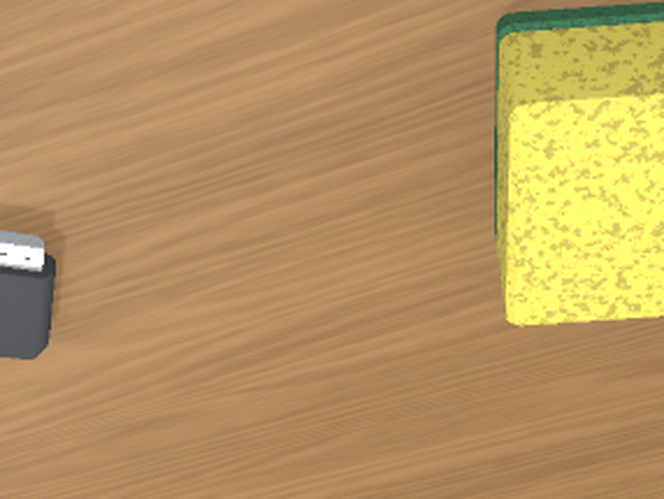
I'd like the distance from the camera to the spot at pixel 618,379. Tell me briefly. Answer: That's 370 mm.
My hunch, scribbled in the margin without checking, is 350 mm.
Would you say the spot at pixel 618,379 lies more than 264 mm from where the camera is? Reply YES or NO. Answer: YES
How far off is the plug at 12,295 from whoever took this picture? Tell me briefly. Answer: Approximately 323 mm.
